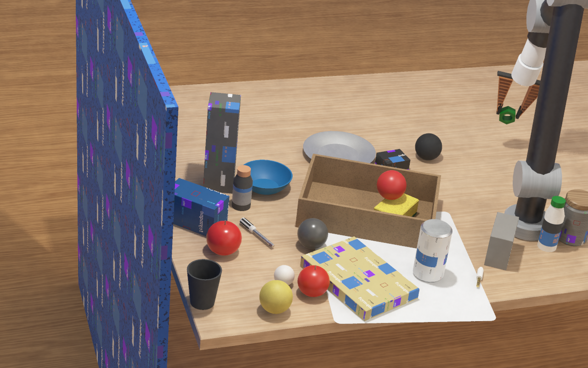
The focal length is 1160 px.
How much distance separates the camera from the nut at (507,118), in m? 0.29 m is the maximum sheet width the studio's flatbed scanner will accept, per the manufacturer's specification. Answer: 2.88 m, roughly.
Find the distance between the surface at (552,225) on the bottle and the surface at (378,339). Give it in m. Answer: Around 0.86 m, point to point.
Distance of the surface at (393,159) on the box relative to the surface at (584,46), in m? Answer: Just about 2.55 m.
